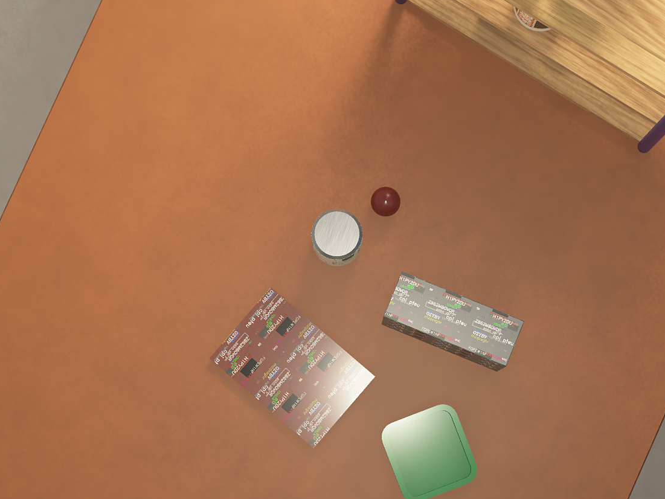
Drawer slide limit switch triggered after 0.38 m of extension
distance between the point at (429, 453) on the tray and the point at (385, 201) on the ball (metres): 0.34
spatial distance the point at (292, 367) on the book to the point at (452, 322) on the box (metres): 0.28
